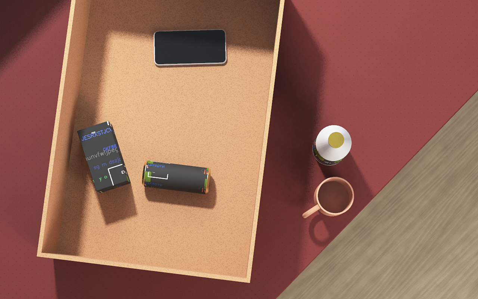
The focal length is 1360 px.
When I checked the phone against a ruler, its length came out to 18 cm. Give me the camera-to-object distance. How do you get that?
Real size ≈ 18.0 cm (as stated)
Endpoints: (154, 48), (226, 46)
Size in pixels = sqrt((226 - 154)^2 + (48 - 46)^2) = 72 px
Depth = focal length * real size / size in pixels = 1360 * 18.0 / 72 = 340.0 cm
